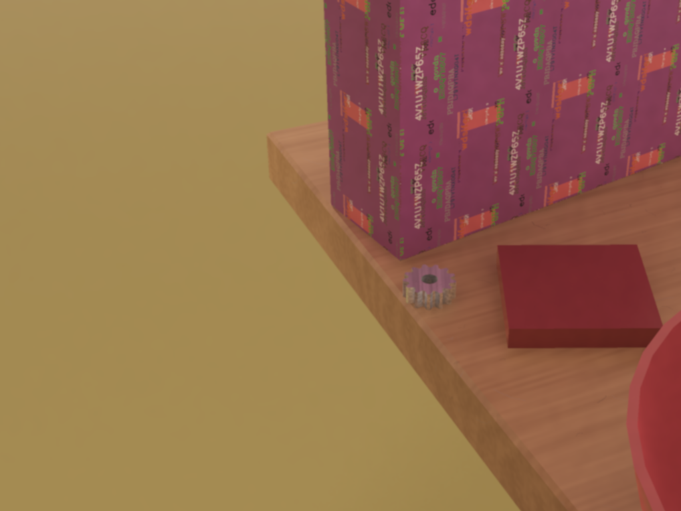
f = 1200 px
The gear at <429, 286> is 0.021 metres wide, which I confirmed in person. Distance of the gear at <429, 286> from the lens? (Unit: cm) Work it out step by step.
Real size = 2.1 cm (as stated)
Opposite edges: (403, 287), (455, 287)
Size in the image = 455 - 403 = 52 px
Distance = focal length · real size / size in the image = 1200 · 2.1 / 52 = 48.5 cm
